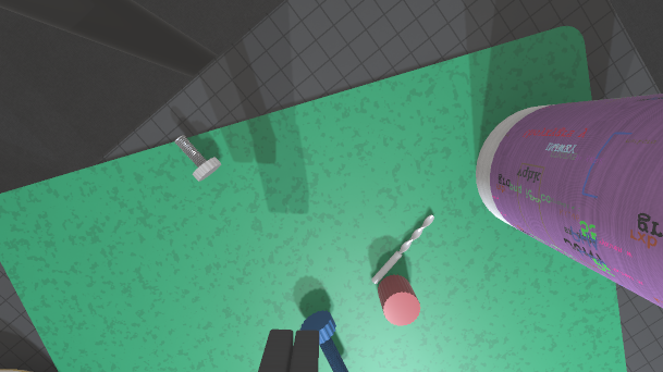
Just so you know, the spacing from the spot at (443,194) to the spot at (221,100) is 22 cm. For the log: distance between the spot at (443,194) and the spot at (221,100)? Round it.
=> 22 cm
